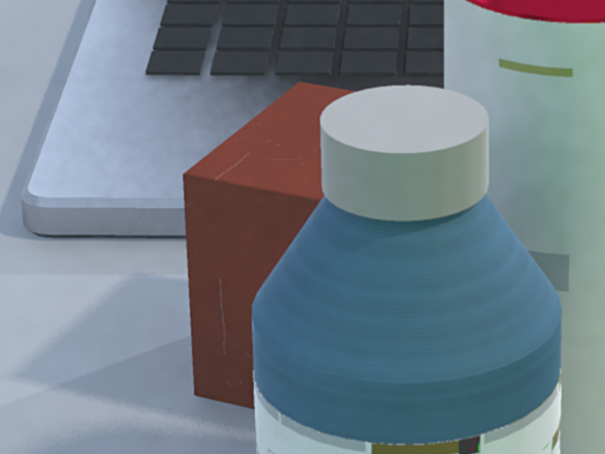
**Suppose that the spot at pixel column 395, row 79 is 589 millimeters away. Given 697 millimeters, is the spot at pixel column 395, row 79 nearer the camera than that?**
Yes

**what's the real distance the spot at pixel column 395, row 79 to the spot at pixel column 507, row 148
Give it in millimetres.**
~198 millimeters

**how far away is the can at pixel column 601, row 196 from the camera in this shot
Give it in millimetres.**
~392 millimeters

